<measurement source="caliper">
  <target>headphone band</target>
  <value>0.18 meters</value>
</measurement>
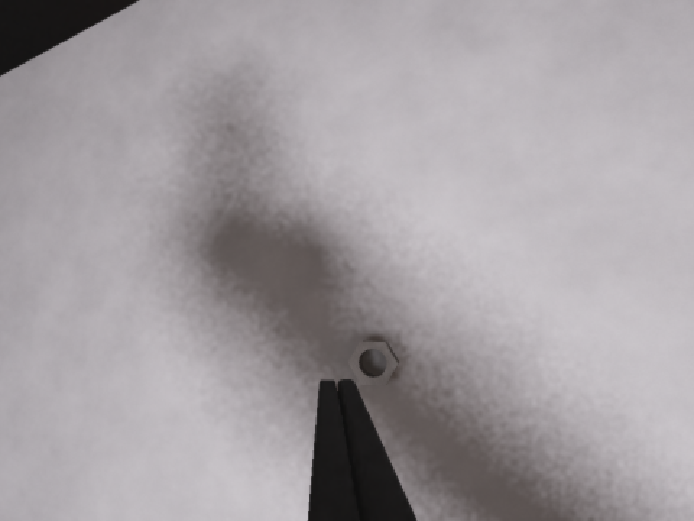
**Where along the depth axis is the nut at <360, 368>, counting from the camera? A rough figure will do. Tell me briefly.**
Somewhere near 0.32 meters.

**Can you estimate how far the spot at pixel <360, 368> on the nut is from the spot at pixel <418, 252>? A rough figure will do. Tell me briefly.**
roughly 0.1 meters

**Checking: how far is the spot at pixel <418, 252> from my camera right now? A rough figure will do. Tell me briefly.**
About 0.34 meters.

